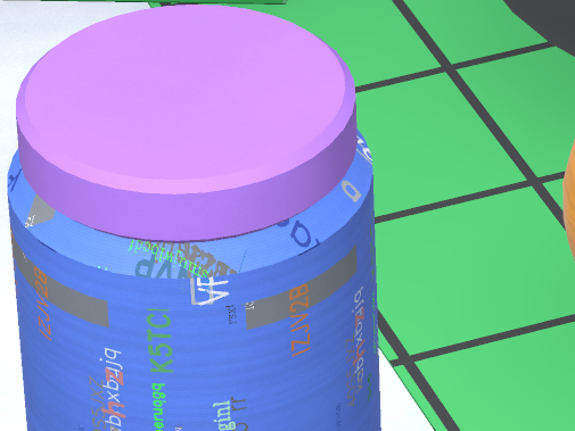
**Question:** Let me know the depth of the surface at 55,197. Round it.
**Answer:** 37 inches from the camera.

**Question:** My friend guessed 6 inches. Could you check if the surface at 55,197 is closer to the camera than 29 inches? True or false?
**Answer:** False

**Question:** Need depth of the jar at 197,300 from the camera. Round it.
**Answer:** About 37 inches from the camera.

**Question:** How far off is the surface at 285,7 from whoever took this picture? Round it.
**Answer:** Estimated at 47 inches.

